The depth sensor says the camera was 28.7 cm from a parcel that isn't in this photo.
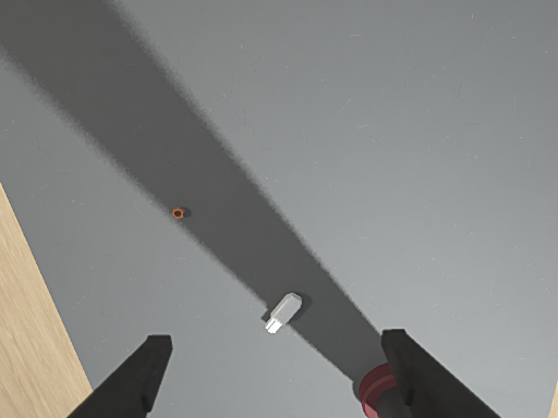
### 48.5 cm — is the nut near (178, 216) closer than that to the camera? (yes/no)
Yes.

